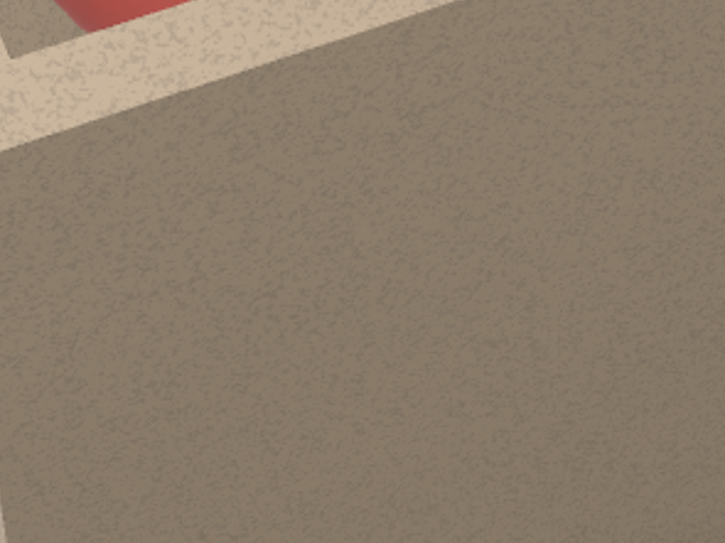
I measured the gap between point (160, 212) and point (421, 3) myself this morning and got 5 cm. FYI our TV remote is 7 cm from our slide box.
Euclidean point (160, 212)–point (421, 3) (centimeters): 5
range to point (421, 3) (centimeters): 49
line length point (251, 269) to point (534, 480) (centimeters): 12
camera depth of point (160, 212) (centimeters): 51
